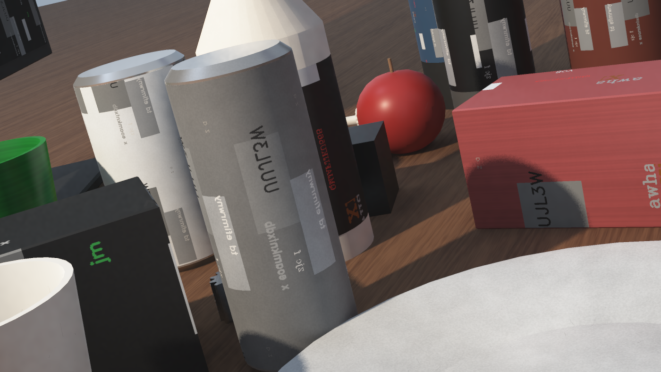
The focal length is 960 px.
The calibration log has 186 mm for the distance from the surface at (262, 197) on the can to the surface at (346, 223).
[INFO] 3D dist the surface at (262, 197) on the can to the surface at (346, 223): 186 mm
